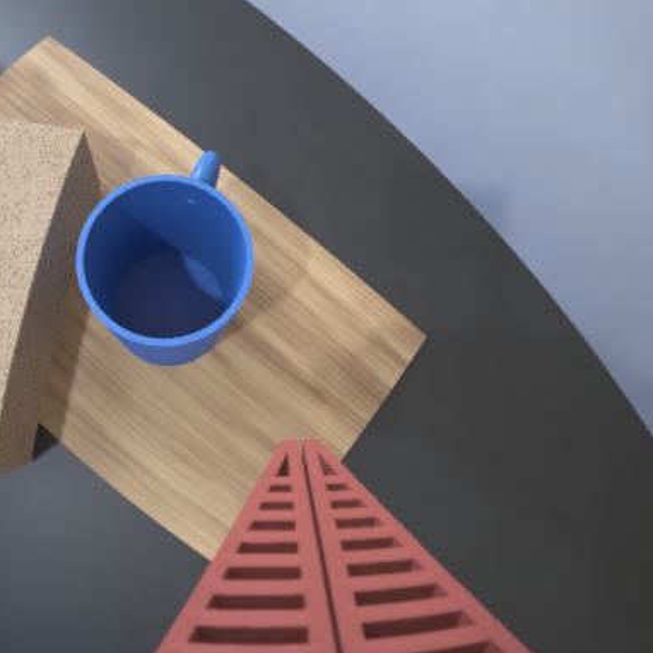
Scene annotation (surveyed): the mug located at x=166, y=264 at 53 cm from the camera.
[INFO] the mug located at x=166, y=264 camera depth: 53 cm.
